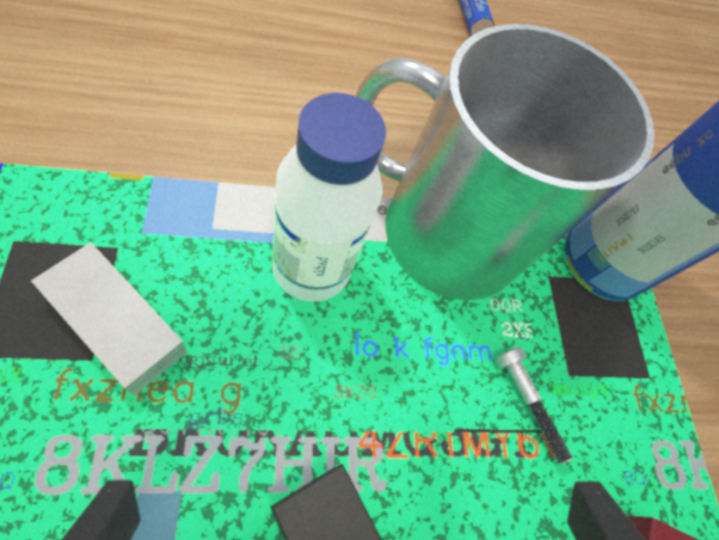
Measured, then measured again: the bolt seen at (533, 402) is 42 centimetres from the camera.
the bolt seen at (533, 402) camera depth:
42 centimetres
